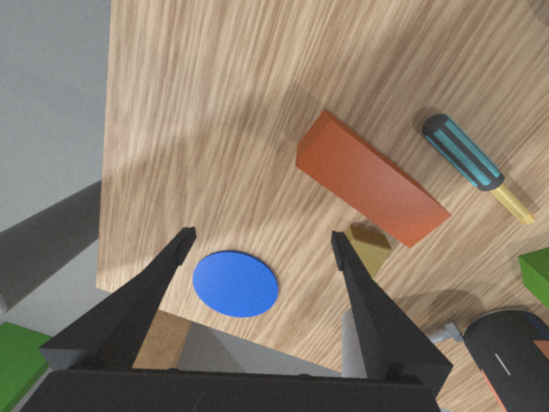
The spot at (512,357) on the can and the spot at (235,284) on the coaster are 25.8 cm apart.
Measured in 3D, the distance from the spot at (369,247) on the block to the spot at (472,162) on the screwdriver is 9.5 cm.
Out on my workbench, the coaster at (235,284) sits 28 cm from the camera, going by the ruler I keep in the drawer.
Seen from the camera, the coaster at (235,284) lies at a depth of 28 cm.
